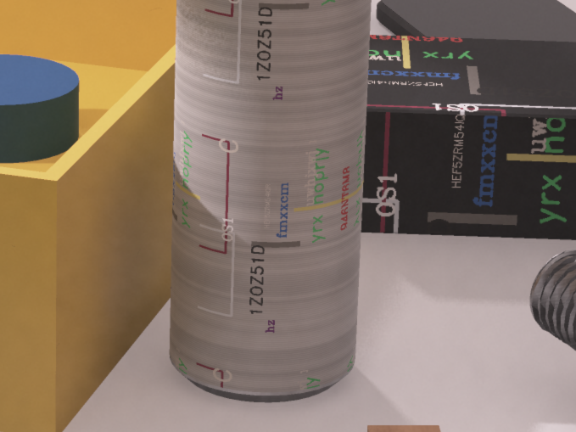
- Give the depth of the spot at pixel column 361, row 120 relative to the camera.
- 808 millimeters
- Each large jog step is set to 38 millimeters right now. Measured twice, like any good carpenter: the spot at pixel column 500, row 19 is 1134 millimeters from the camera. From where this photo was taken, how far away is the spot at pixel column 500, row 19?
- 1134 millimeters
